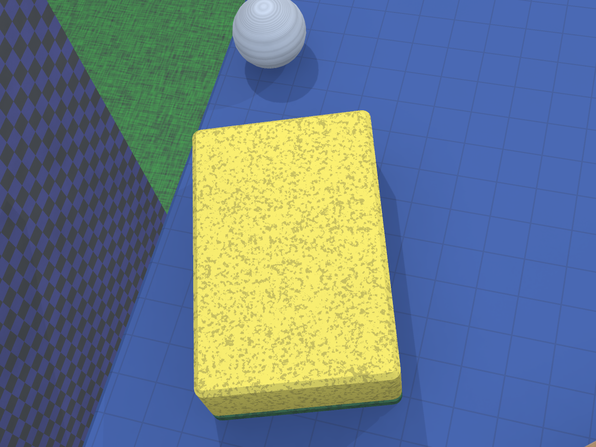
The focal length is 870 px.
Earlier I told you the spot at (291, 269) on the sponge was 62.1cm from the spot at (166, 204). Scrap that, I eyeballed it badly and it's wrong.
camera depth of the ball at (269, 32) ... 37.7cm.
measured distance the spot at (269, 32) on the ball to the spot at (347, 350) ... 15cm.
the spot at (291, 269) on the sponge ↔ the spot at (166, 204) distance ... 79.4cm.
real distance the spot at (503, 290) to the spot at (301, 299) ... 8.5cm.
